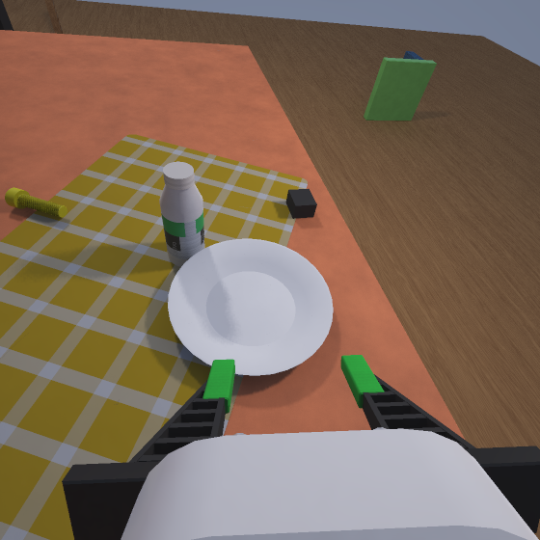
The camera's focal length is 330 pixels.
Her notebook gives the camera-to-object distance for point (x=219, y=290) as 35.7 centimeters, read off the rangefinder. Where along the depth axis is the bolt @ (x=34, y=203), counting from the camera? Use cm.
39 centimeters.
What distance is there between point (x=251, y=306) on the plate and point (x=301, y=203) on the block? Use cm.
16.9 centimeters.
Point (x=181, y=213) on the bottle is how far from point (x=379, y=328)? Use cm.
23.7 centimeters.
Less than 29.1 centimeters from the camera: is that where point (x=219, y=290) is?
Nope.
